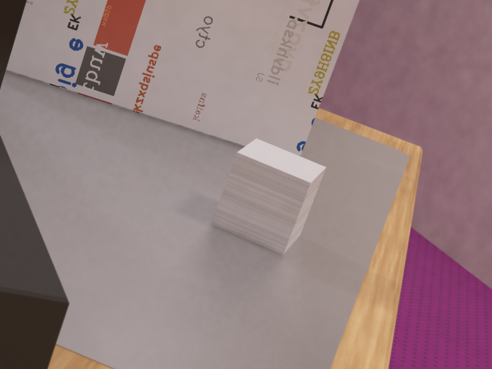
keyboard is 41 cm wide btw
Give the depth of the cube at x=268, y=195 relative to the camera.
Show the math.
Physical span: about 3.4 cm
Edges: (227, 179), (309, 212)
Span in the image = sqrt((309 - 227)^2 + (212 - 179)^2) = 88 px
Focal length: about 1330 px
Depth = focal length * physical span / span in the image = 1330 * 3.4 / 88 = 51.4 cm
